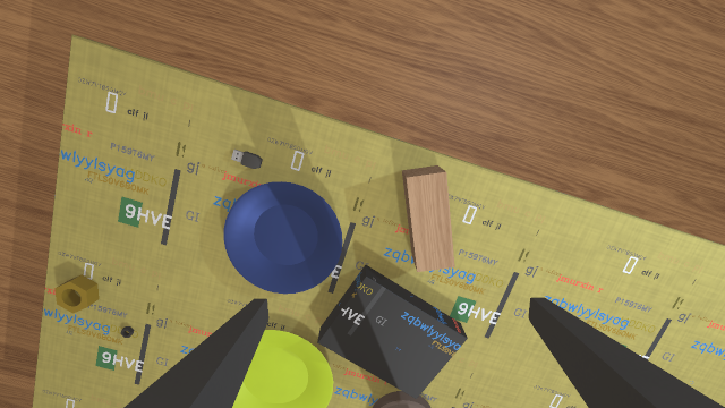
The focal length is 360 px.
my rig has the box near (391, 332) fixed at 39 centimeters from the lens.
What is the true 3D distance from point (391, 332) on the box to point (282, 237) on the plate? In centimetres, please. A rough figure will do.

16 centimeters

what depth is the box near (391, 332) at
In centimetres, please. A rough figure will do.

39 centimeters

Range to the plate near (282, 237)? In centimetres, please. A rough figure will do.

39 centimeters

